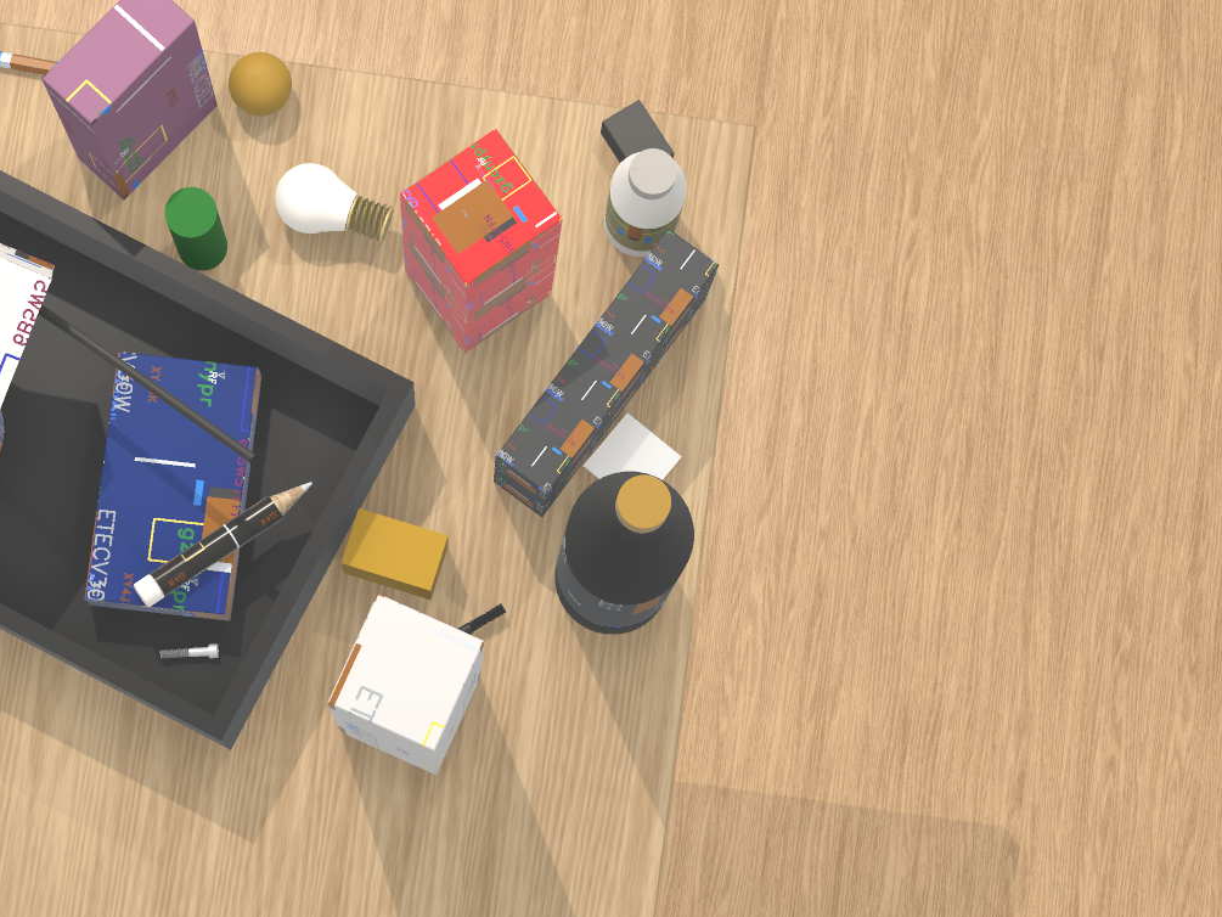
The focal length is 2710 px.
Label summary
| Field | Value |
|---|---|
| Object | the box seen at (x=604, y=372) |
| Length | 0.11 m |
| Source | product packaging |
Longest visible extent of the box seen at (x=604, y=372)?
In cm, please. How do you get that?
Real size ≈ 11.0 cm (as stated)
So the length is 11.0 cm.
